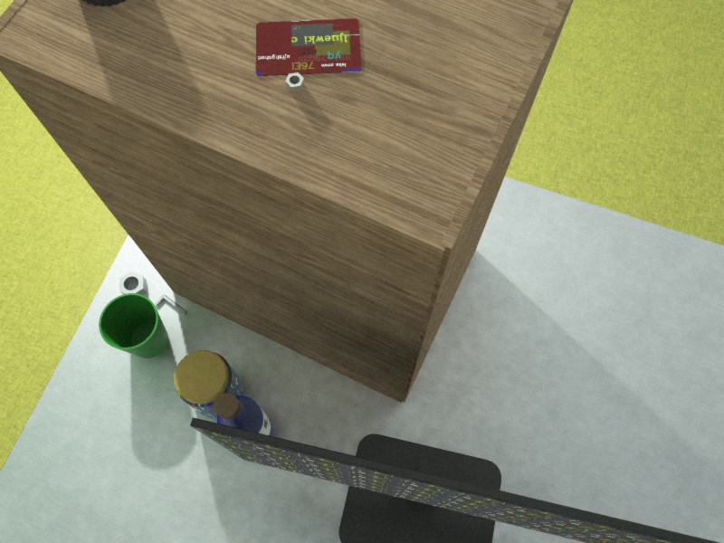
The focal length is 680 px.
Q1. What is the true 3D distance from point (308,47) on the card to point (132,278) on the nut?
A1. 0.689 m

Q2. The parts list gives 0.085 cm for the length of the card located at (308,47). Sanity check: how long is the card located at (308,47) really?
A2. Roughly 0.085 m. The 0.085 cm figure must have the wrong number or unit.

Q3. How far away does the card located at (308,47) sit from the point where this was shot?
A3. 0.561 m

